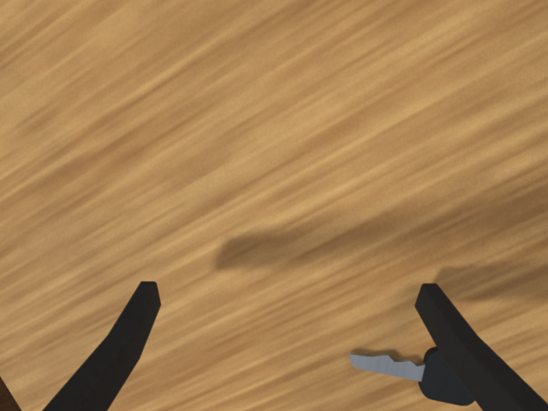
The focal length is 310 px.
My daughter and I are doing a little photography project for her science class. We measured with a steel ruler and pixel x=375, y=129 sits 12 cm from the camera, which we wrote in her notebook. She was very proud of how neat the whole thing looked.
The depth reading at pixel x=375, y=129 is 12 cm.
